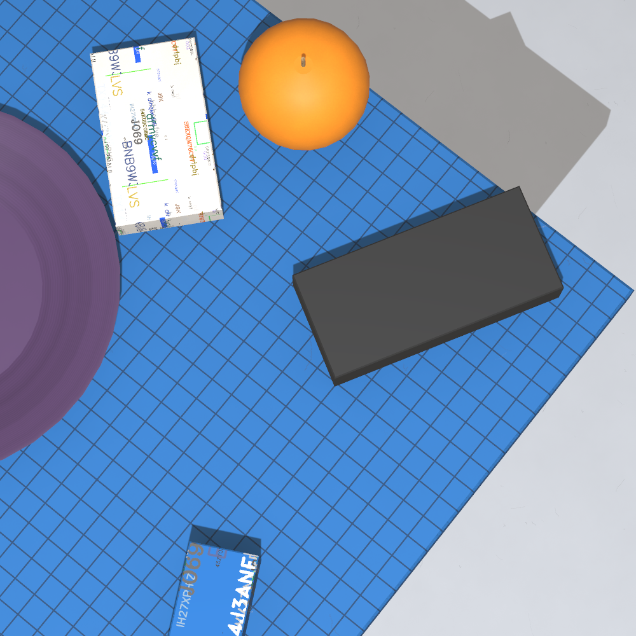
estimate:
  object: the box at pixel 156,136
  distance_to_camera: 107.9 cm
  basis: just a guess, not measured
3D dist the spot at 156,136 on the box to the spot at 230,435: 18.2 cm
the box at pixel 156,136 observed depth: 117.5 cm
